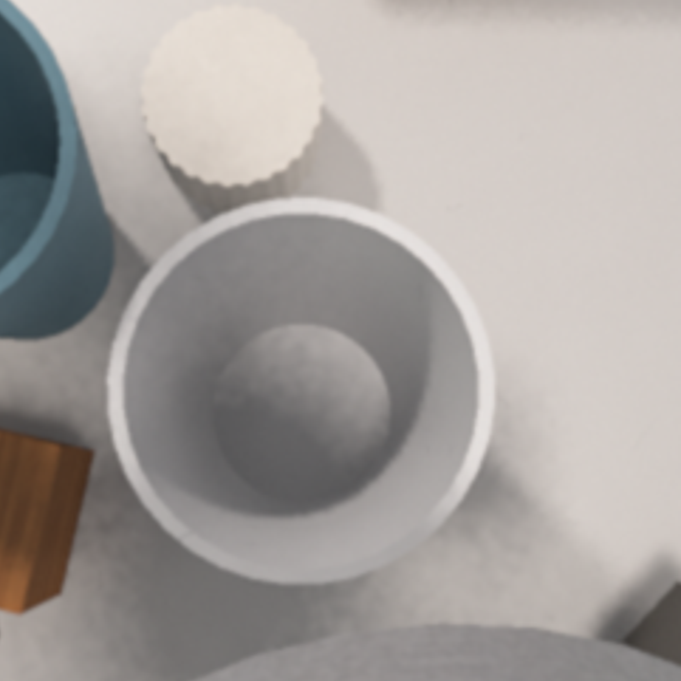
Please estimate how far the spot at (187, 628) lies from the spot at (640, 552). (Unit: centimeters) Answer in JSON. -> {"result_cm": 12.5}
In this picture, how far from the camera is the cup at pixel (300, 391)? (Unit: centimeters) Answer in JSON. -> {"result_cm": 27.4}
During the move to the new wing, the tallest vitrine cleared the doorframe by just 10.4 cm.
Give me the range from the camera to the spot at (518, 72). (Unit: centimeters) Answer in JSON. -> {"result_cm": 29.2}
